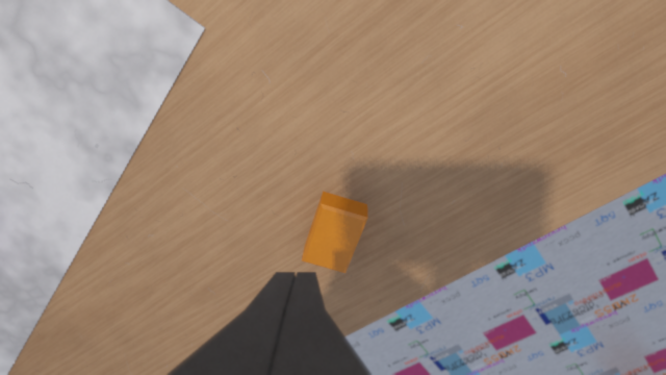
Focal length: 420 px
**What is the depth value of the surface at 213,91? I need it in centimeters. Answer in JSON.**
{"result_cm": 19}

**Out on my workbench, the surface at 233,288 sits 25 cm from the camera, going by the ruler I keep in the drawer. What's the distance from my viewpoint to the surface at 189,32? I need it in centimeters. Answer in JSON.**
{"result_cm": 18.4}

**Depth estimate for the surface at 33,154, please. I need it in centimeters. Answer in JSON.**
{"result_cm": 21.5}

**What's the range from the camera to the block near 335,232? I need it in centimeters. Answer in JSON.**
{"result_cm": 21}

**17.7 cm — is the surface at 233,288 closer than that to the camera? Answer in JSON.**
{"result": false}

